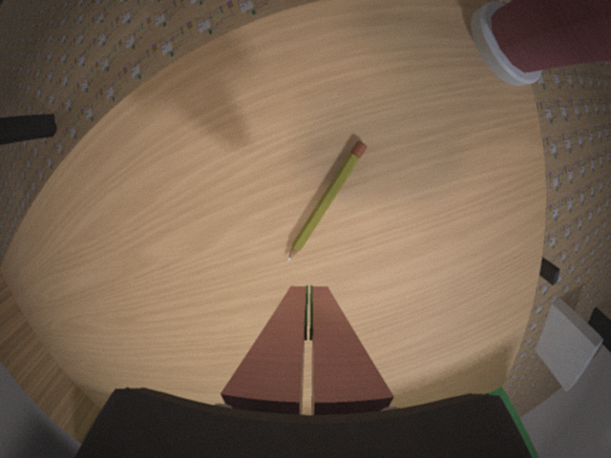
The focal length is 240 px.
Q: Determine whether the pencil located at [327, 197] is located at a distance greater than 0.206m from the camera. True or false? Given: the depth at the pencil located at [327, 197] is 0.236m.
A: true
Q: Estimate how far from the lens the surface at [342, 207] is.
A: approx. 0.25m
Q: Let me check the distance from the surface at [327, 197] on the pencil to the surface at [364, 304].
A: approx. 0.15m
